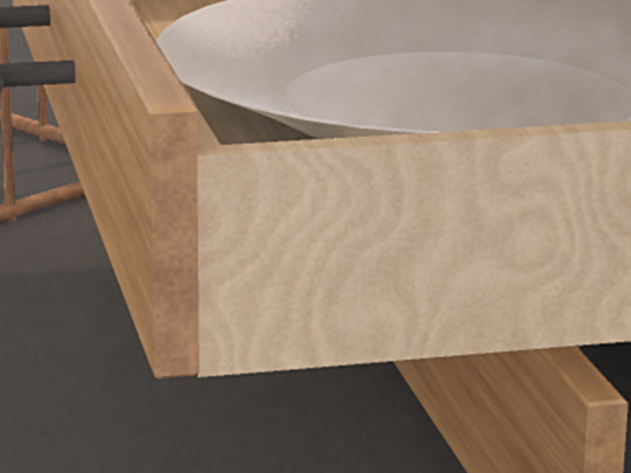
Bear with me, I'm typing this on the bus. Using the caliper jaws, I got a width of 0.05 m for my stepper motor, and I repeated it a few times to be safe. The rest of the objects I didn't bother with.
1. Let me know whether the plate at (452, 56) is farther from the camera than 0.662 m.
yes
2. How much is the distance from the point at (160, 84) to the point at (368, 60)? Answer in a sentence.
The vector from the point at (160, 84) to the point at (368, 60) has a length of 0.297 m.
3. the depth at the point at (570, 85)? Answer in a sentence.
The camera sees the point at (570, 85) at a depth of 0.78 m.
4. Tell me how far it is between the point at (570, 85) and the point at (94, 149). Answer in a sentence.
Between the point at (570, 85) and the point at (94, 149), the distance is 0.23 m.
